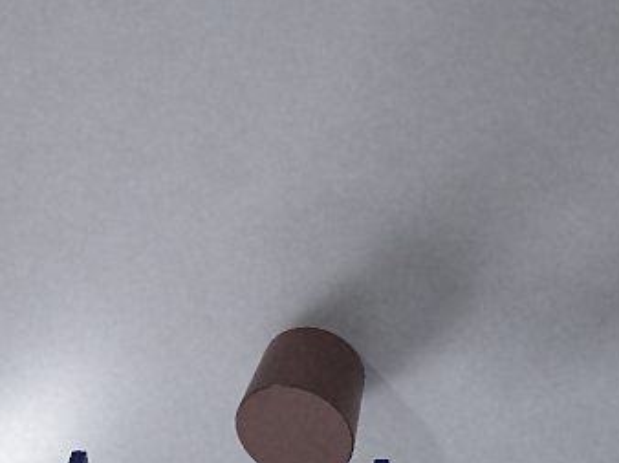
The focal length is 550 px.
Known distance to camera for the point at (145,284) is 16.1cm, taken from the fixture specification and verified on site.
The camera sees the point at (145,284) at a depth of 16.1cm.
